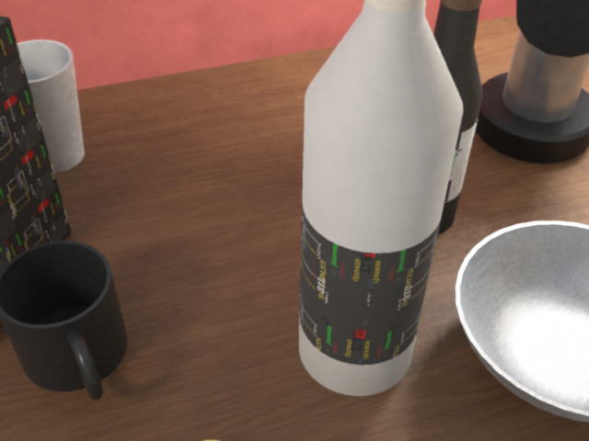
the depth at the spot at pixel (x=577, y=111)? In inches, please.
29.1 inches
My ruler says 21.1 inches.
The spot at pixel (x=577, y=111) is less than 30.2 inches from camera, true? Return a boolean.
true
